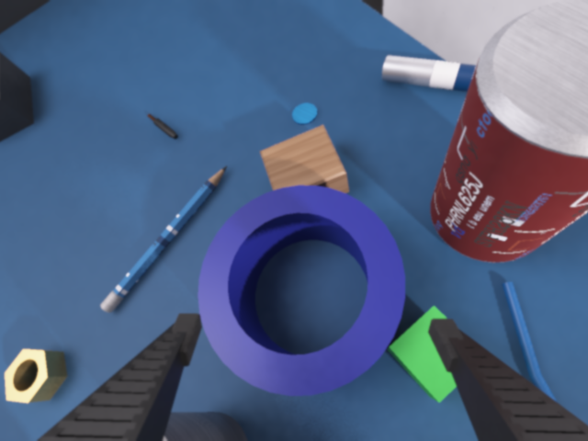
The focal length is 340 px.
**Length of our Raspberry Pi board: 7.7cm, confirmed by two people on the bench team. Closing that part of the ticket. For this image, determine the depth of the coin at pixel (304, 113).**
About 27.9cm from the camera.

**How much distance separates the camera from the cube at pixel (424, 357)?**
16.7cm or so.

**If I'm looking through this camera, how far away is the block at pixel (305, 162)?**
Its depth is about 22.8cm.

